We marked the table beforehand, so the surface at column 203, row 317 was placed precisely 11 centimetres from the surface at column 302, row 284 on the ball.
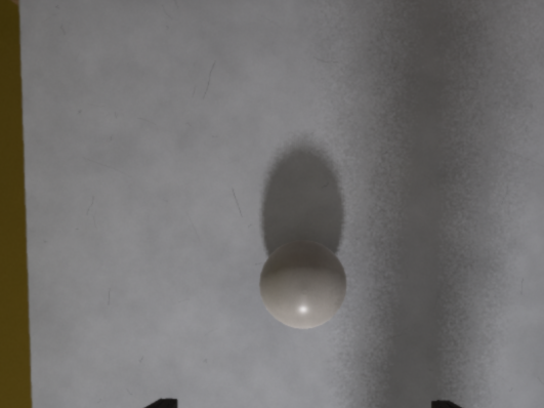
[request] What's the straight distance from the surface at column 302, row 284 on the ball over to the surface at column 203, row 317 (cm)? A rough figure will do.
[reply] 11
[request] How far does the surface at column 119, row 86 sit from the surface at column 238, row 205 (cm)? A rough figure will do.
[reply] 14
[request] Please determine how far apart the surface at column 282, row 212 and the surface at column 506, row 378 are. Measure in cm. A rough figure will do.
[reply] 23
